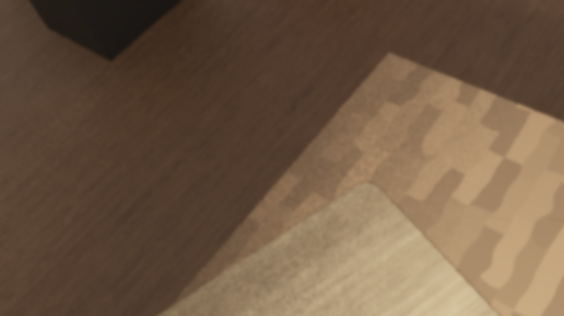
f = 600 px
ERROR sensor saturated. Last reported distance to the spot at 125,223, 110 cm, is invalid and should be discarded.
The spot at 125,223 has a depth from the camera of 166.1 cm.
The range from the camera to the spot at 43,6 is 208.5 cm.
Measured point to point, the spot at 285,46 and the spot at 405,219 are 151.6 cm apart.
